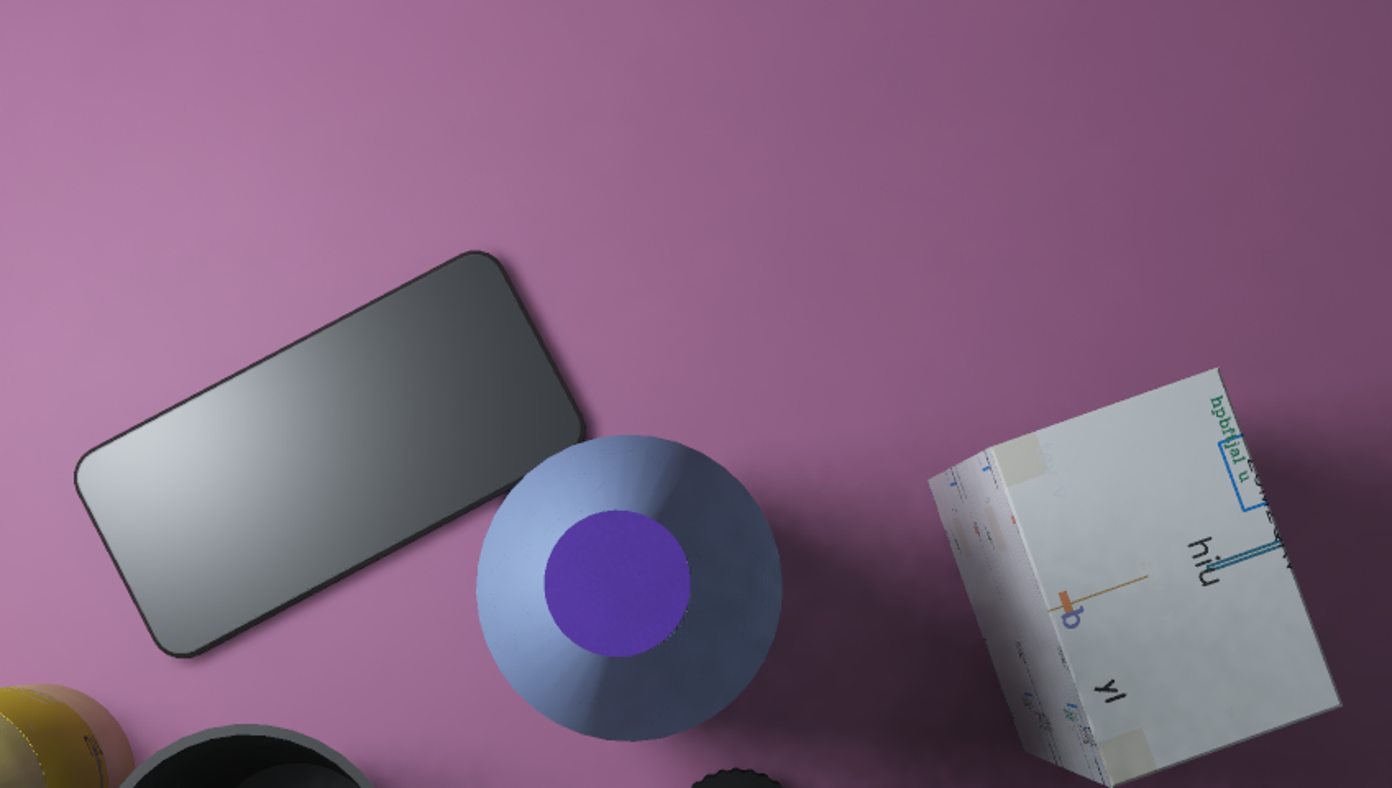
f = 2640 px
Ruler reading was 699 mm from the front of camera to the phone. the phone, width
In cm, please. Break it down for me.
Distance from the camera = 69.9 cm (as stated)
Edges: (274, 351), (383, 557)
Size in pixels = √((383 − 274)² + (557 − 351)²) = 233 px
Actual size = distance from the camera × size in pixels ÷ focal length = 69.9 × 233 ÷ 2640 = 6.2 cm
